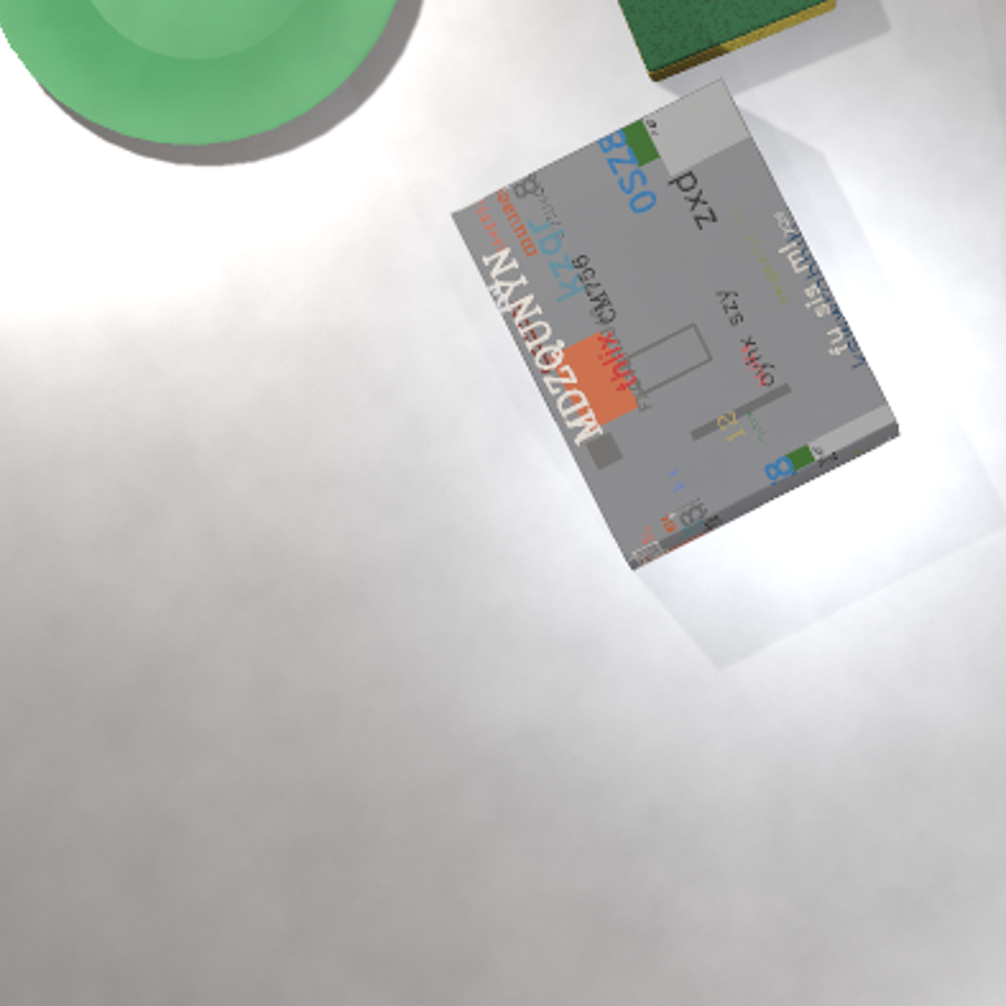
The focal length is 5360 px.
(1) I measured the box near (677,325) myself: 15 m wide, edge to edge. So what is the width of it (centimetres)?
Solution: About 15 centimeters, going by the photo. Is 15 m a typo?
